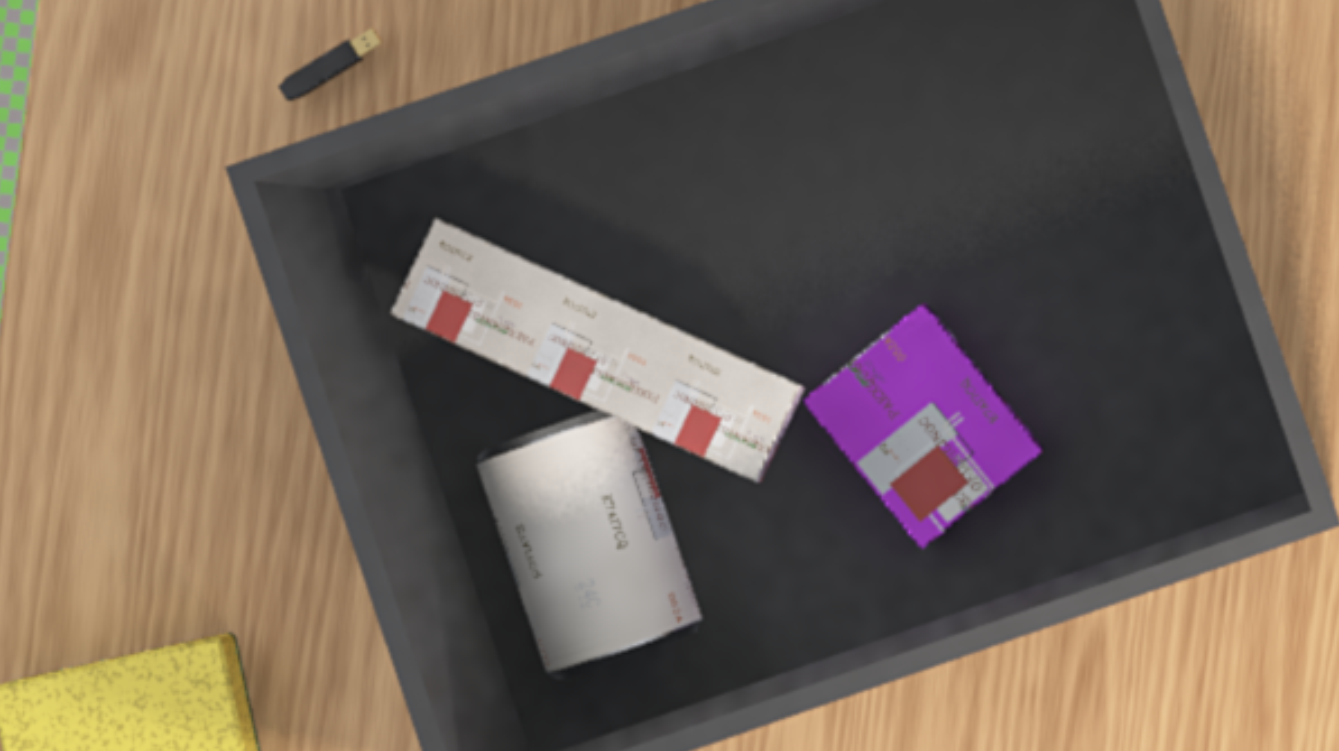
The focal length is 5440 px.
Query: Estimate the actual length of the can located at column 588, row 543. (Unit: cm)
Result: 11 cm
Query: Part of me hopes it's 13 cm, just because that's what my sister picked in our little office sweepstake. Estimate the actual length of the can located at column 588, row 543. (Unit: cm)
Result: 11 cm
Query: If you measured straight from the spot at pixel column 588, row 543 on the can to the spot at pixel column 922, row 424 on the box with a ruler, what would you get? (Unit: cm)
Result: 16 cm
